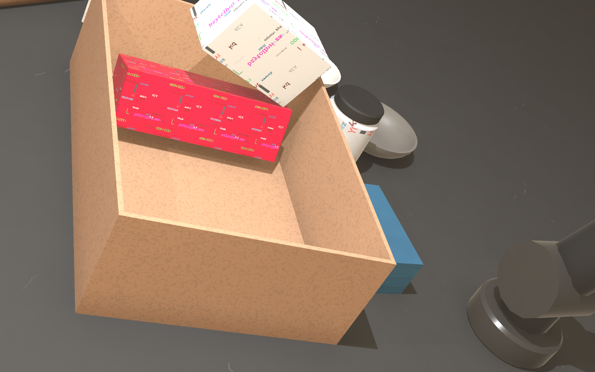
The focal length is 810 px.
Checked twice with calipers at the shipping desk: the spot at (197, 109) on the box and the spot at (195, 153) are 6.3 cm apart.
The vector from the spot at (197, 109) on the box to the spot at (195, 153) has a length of 6.3 cm.
